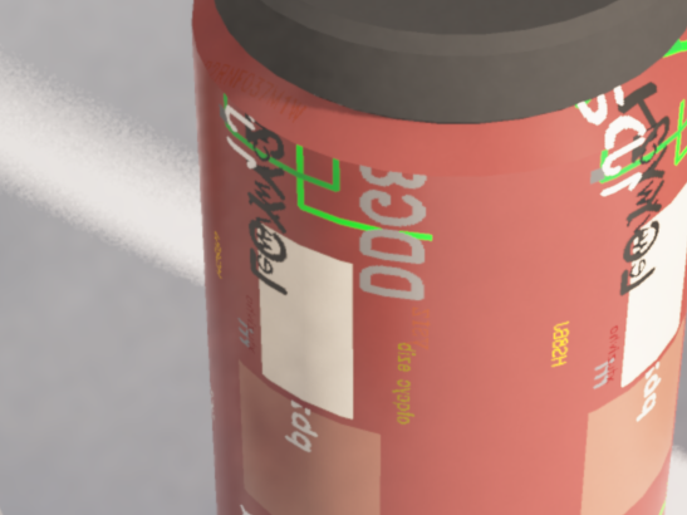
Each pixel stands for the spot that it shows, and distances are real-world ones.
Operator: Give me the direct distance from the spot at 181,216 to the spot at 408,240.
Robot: 7.2in
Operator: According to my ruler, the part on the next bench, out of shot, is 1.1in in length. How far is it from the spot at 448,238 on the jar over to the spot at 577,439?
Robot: 1.9in
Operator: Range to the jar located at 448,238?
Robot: 14.5in
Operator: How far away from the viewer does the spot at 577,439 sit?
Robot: 15.8in
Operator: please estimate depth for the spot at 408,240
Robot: 14.6in
